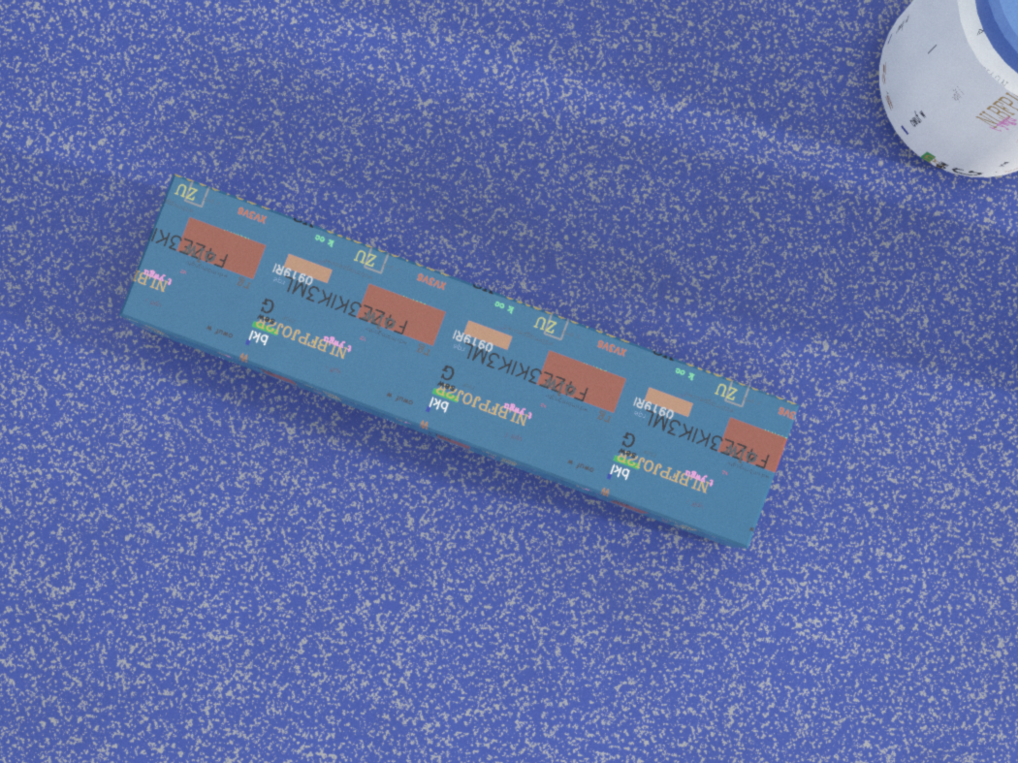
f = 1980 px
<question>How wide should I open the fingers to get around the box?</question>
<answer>In reality, the box is 4.5cm wide.</answer>
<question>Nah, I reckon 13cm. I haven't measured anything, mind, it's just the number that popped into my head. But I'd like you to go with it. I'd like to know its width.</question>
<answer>Width-wise, the box comes in at 4.5cm.</answer>
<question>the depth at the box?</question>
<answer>Along the camera's viewing axis, the box is 57.2cm out.</answer>
